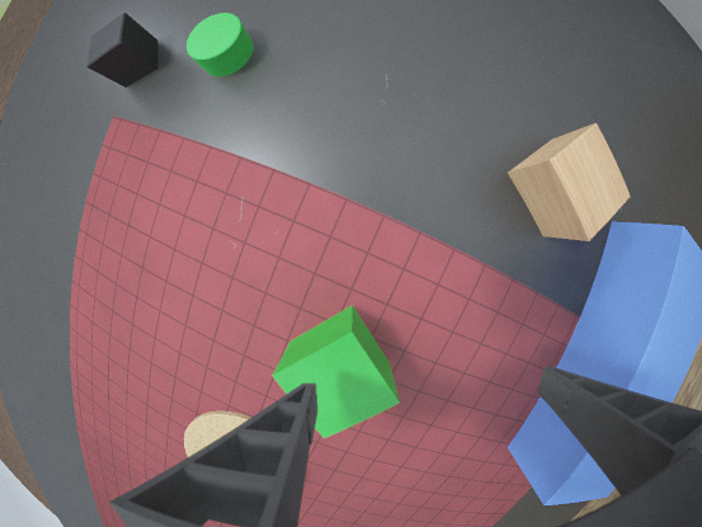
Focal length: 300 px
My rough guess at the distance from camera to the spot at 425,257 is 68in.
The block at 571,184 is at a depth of 4in.
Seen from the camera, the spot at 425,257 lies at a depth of 6in.
